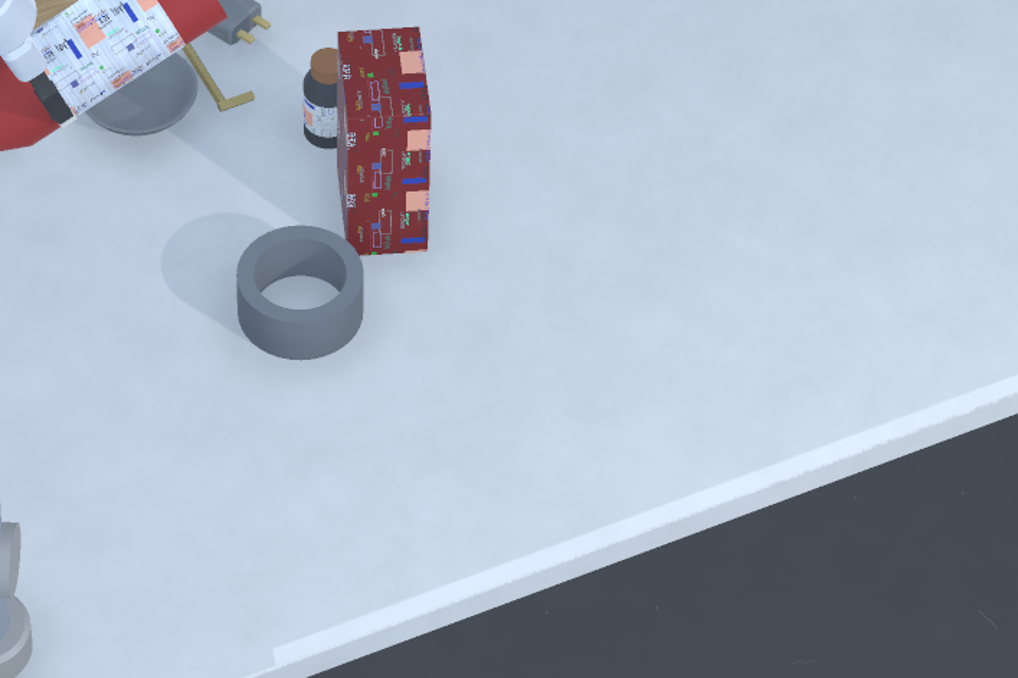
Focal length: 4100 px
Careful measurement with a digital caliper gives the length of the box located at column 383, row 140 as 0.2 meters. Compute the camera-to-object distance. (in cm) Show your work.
Physical size ≈ 20.0 cm (your figure)
Endpoints: (384, 29), (384, 254)
Size in the image = 254 - 29 = 225 px
Depth = focal length × physical size / size in the image = 4100 × 20.0 / 225 = 364.4 cm
